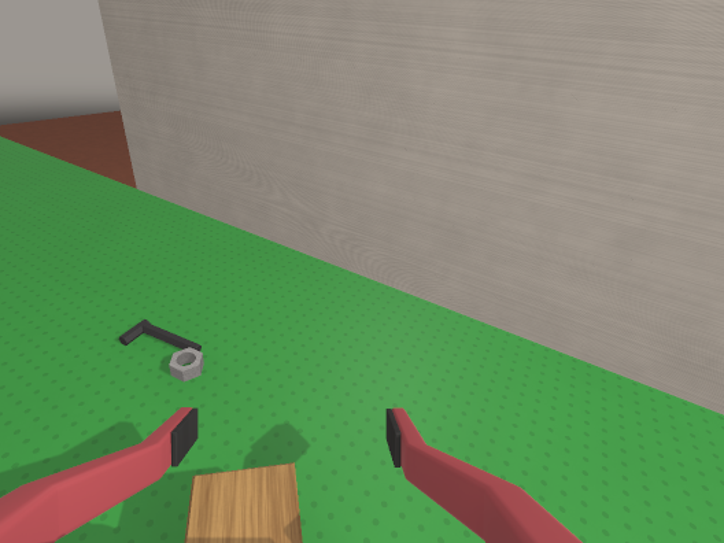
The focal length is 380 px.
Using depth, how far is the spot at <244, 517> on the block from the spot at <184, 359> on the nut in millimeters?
Approx. 116 millimetres.
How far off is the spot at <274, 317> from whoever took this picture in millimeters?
Approx. 259 millimetres.
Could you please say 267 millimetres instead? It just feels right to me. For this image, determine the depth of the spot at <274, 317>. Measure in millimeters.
Approx. 259 millimetres.
